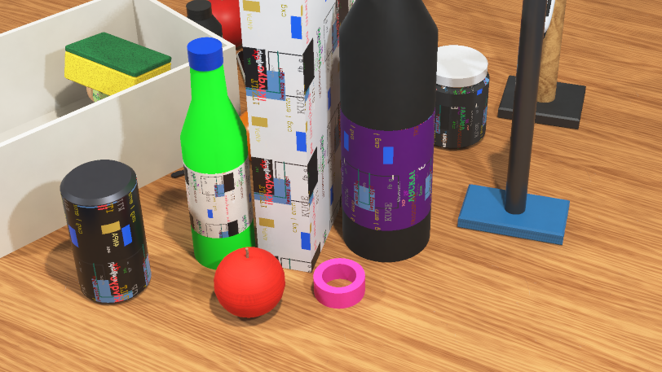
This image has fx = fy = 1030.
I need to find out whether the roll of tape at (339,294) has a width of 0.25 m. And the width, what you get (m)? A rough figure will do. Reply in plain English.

0.05 m, roughly.

